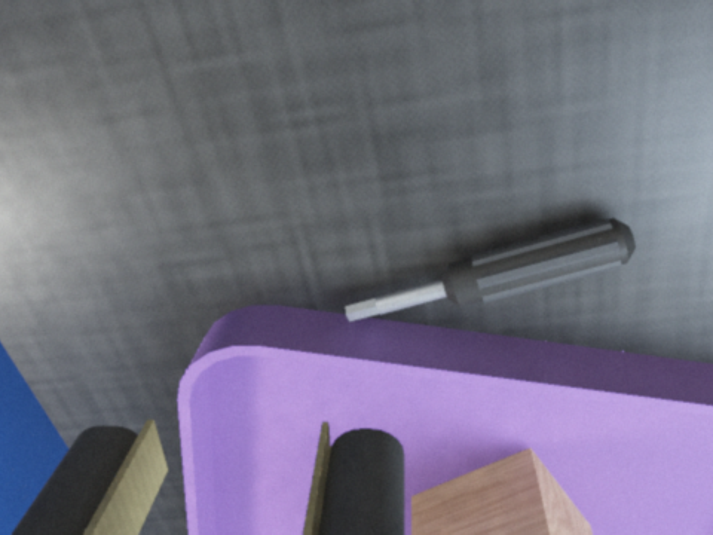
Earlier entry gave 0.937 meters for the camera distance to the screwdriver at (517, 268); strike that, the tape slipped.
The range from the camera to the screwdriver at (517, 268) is 0.15 meters.
